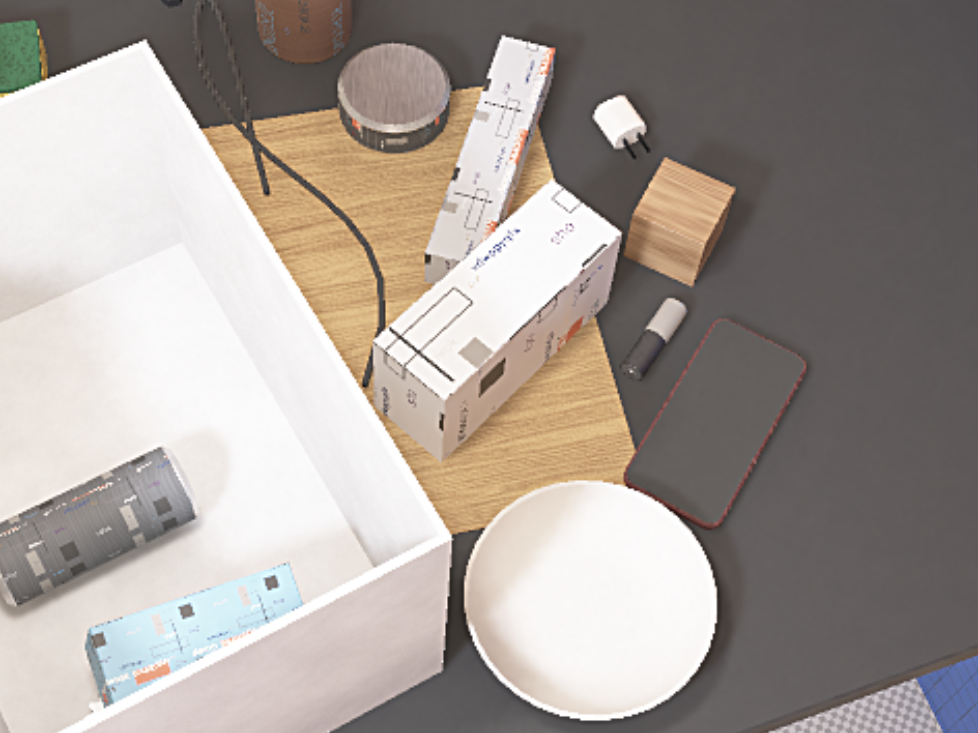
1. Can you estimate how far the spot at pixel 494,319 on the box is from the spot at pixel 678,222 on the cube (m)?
About 0.176 meters
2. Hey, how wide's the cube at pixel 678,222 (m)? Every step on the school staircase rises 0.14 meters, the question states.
About 0.059 meters
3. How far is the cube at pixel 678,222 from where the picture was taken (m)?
About 1.165 meters
